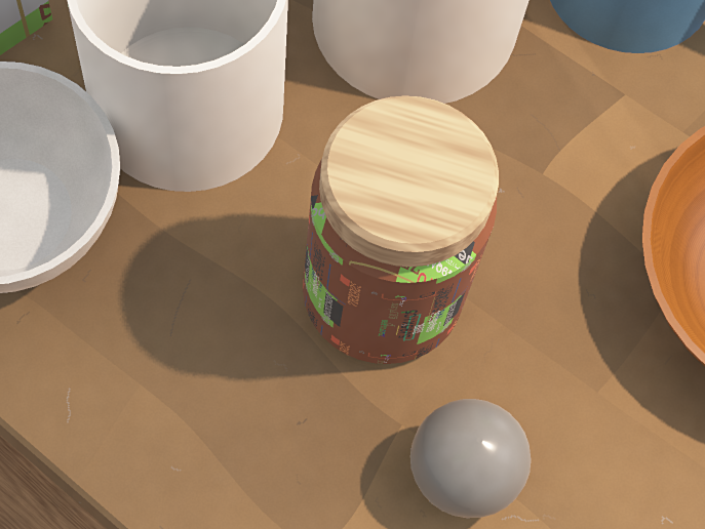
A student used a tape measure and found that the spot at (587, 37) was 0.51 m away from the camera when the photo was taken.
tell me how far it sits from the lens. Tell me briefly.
0.51 m from the camera.
